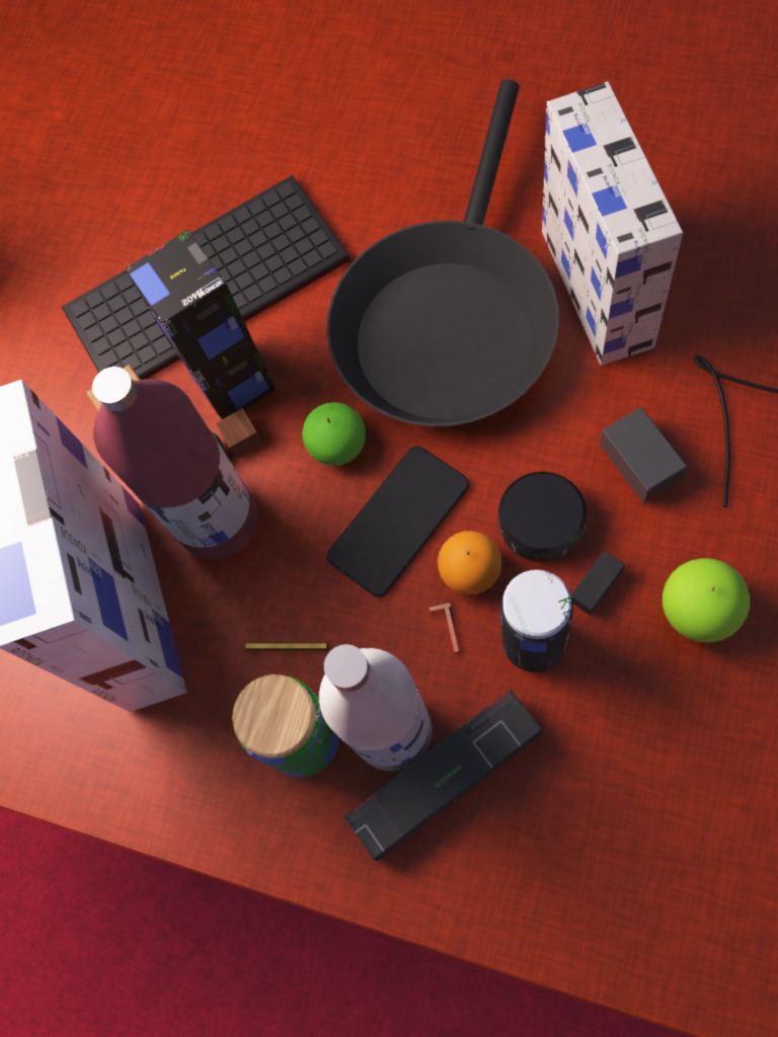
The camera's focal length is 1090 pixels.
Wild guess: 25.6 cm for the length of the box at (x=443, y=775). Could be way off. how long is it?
Approximately 18.8 cm.
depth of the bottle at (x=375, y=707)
81.5 cm from the camera.
